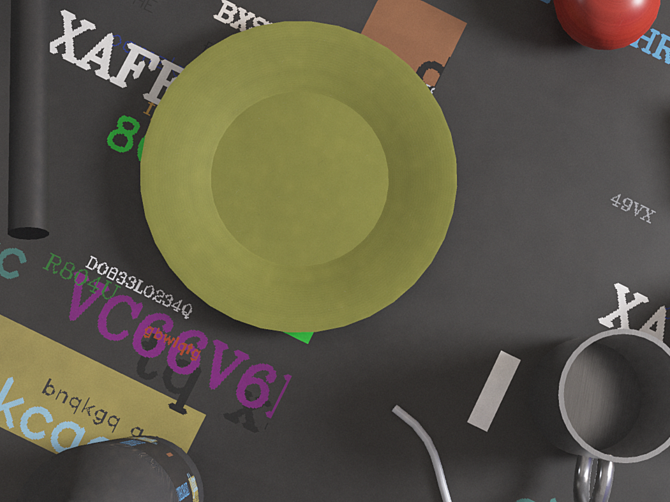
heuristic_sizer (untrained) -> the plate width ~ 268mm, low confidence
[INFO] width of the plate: 197mm
